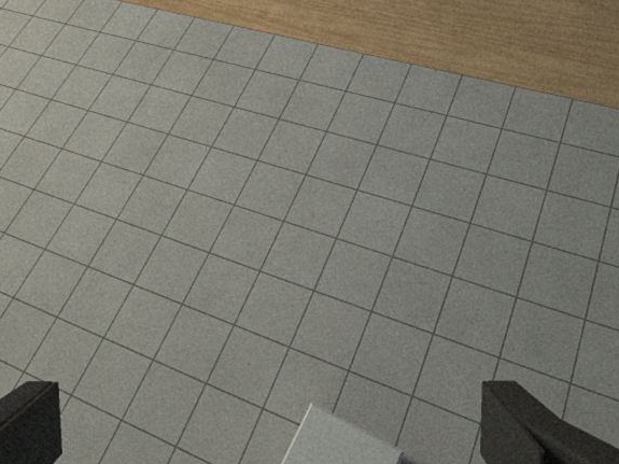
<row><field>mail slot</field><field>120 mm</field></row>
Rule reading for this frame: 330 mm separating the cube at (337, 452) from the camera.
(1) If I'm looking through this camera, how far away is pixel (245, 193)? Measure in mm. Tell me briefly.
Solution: The range from the camera to pixel (245, 193) is 490 mm.
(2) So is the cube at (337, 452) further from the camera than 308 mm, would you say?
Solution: yes
